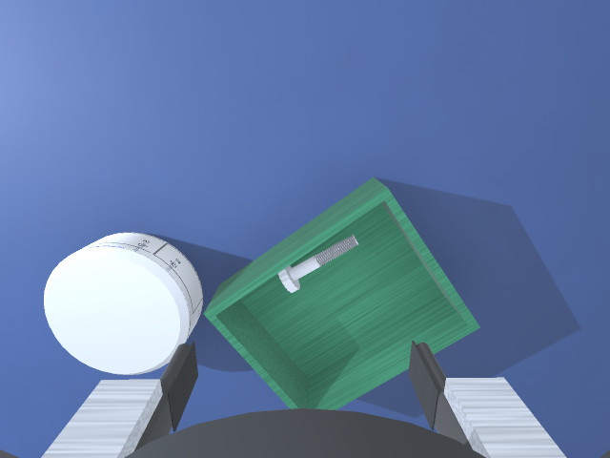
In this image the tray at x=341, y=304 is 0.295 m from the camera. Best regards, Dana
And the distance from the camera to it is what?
0.295 m
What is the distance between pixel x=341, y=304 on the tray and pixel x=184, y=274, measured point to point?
0.134 m
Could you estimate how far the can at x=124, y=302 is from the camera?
0.25 m
